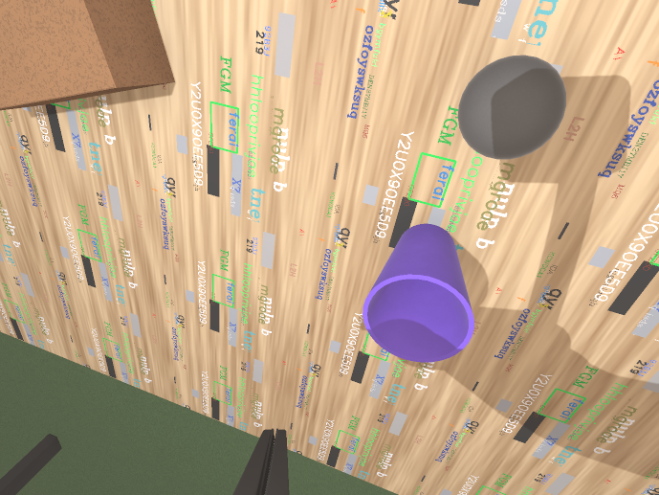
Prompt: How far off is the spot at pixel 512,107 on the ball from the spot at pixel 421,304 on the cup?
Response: 14.6 cm.

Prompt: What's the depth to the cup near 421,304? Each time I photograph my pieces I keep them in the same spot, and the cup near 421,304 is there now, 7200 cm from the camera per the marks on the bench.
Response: Roughly 26.8 cm. The 7200 cm figure must have the wrong number or unit.

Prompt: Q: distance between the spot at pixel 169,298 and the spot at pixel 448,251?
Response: 32.6 cm.

